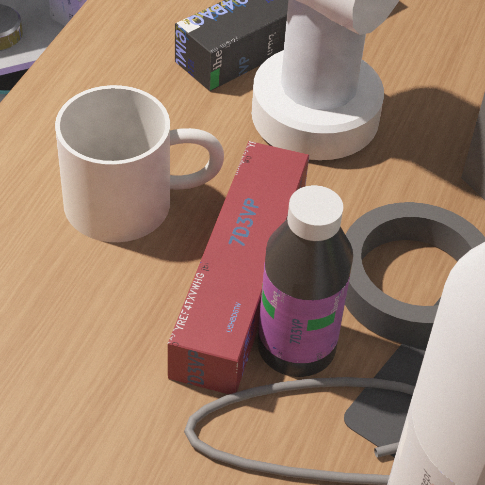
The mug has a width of 0.098 meters.
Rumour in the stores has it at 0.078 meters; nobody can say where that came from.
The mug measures 0.098 meters across.
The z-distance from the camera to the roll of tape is 0.782 meters.
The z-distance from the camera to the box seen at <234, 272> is 0.72 meters.
